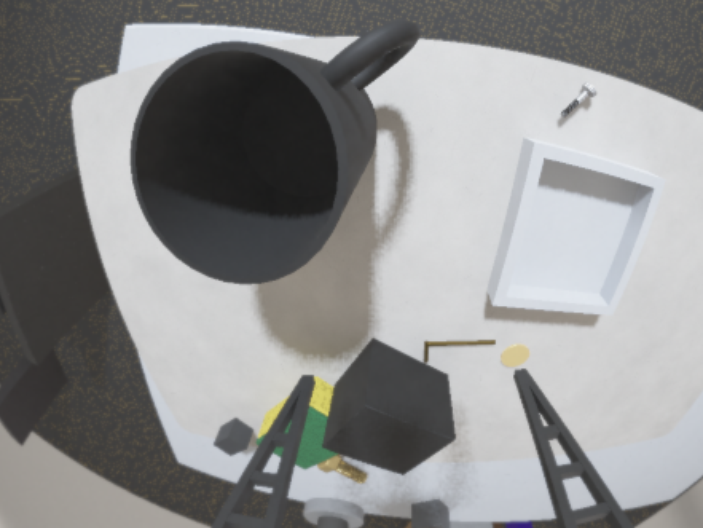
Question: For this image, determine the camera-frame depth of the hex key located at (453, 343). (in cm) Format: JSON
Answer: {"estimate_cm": 24.4}

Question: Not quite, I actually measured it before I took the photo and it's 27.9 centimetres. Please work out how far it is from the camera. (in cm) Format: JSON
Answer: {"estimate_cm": 27.9}

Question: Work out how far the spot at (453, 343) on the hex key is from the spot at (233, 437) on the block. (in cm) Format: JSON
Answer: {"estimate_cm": 27.9}

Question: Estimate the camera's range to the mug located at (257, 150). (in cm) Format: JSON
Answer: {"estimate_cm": 22.4}

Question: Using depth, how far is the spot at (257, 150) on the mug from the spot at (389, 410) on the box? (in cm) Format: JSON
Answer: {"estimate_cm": 20.3}

